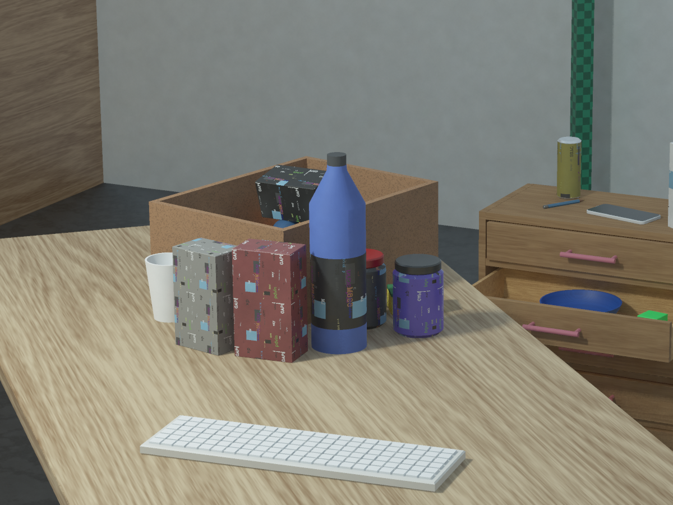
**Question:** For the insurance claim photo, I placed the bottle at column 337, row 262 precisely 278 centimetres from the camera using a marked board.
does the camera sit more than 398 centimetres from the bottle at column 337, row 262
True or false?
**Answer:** false

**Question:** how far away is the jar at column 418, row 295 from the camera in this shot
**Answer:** 285 centimetres

